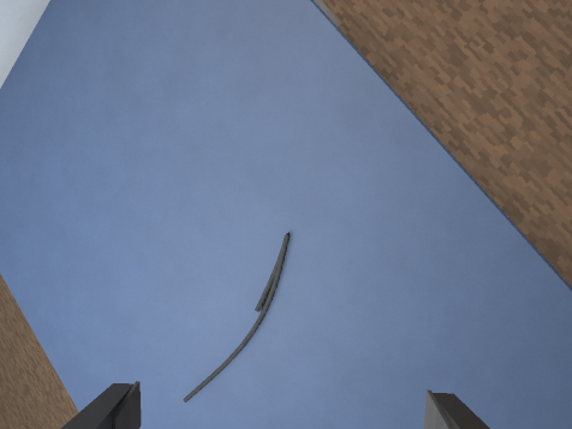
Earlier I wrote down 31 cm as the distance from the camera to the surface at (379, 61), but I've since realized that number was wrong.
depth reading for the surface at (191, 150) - 46 cm
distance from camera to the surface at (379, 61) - 109 cm
